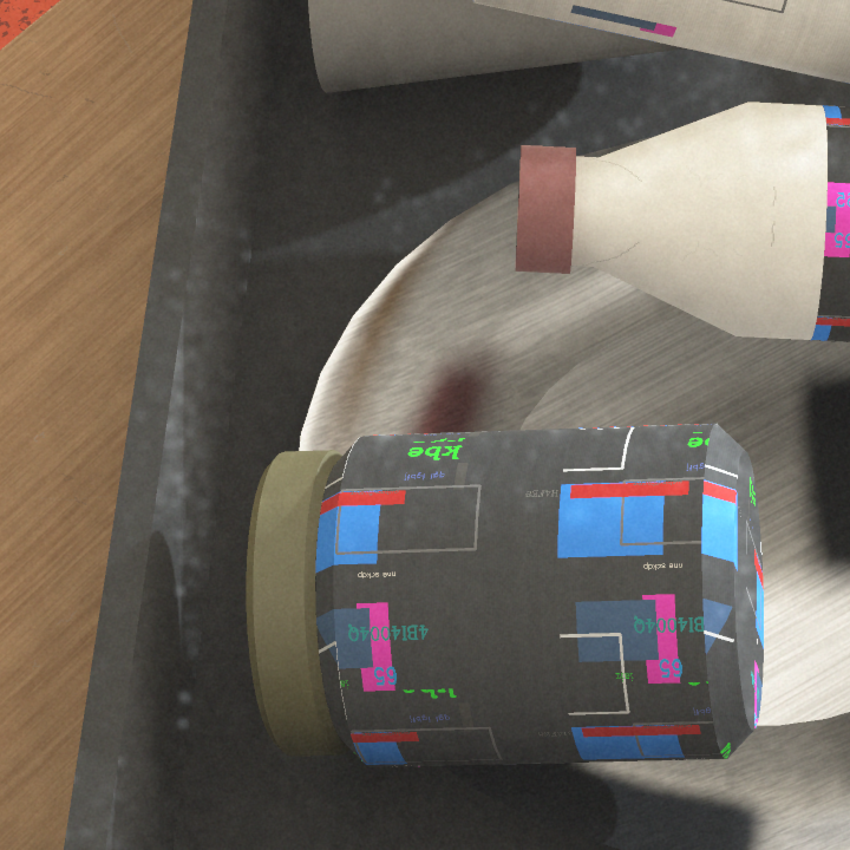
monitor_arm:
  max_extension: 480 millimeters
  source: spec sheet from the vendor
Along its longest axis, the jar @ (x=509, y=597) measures 114 millimeters.
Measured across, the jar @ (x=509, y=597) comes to 71 millimeters.
